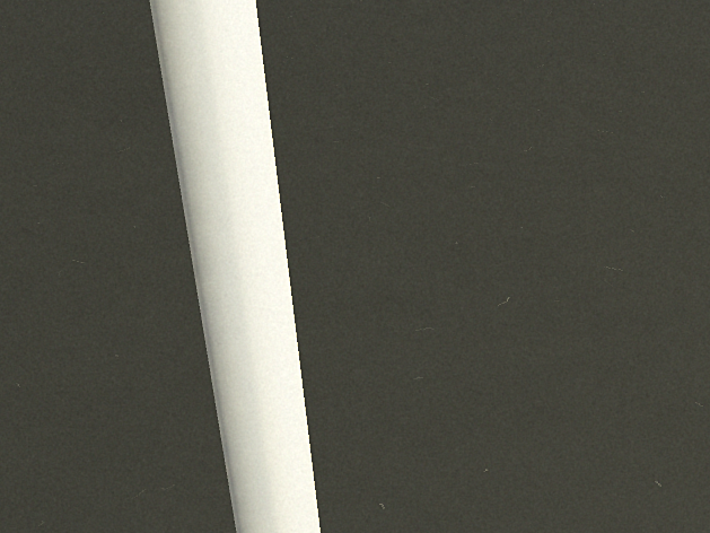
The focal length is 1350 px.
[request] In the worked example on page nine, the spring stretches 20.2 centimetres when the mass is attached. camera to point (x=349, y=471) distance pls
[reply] ~66.9 centimetres
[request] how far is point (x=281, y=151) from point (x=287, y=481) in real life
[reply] ~109.5 centimetres
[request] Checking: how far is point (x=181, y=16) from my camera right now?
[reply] ~14.8 centimetres
